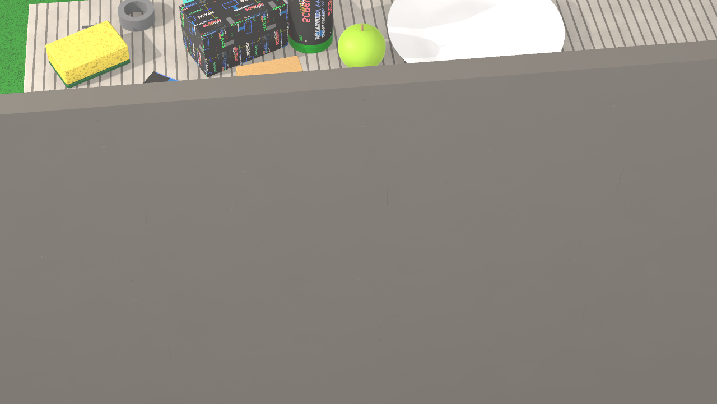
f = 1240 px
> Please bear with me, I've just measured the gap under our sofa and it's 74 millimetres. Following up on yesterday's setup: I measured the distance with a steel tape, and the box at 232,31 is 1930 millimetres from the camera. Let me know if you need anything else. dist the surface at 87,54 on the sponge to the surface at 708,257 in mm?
1048
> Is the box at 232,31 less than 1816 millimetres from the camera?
No
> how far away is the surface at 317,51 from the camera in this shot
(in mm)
2009
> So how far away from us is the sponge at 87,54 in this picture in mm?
1942
